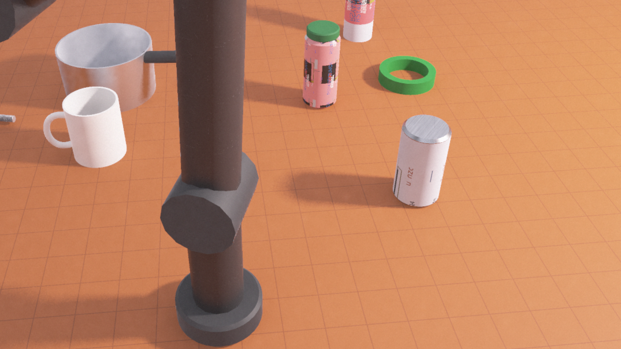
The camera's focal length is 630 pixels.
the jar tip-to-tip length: 0.152 m.
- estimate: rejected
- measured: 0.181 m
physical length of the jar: 0.181 m.
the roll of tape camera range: 1.355 m.
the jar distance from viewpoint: 1.26 m.
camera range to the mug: 1.14 m.
